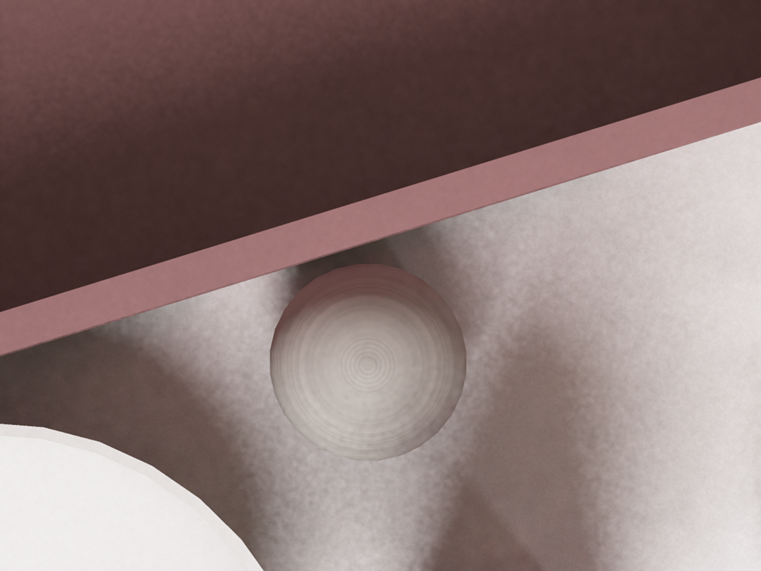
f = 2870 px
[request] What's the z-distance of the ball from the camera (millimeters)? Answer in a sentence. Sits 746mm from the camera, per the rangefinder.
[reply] It's 746mm, as stated.
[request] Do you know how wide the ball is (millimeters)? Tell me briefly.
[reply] 52mm
